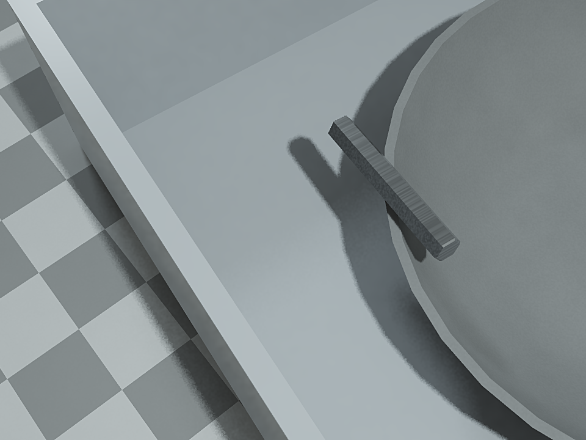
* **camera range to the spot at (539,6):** 11 inches
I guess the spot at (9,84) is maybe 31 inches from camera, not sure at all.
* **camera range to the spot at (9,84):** 12 inches
